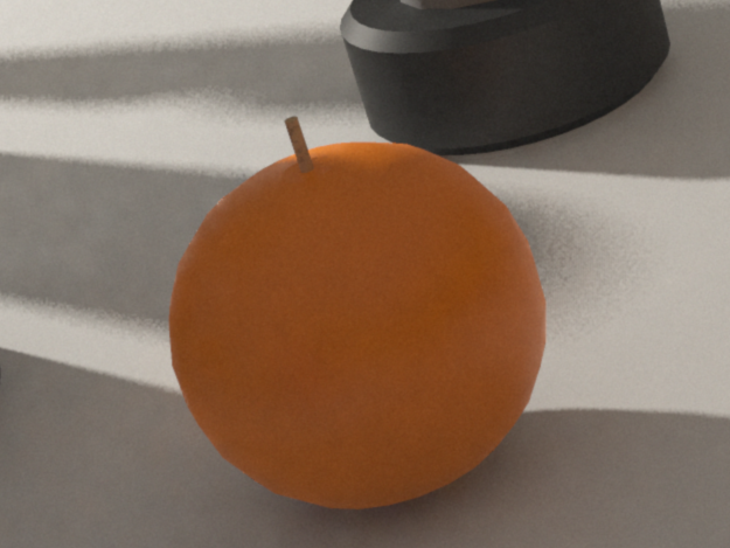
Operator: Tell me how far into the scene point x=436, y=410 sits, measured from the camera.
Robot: Roughly 349 mm
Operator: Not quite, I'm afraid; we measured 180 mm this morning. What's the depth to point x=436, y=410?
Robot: 180 mm
